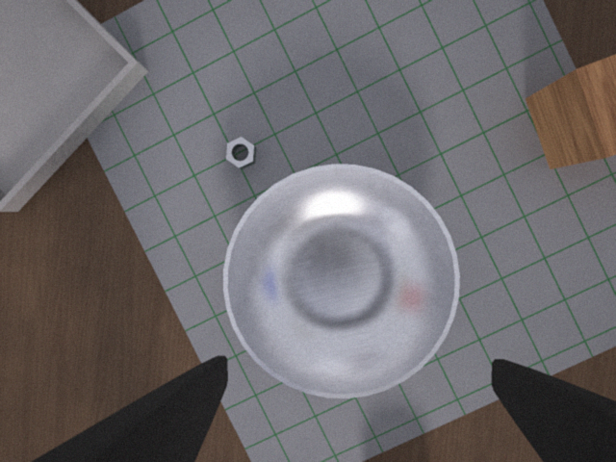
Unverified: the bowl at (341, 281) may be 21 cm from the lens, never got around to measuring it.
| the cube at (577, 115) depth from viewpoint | 22.4 cm |
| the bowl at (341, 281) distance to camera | 27.3 cm |
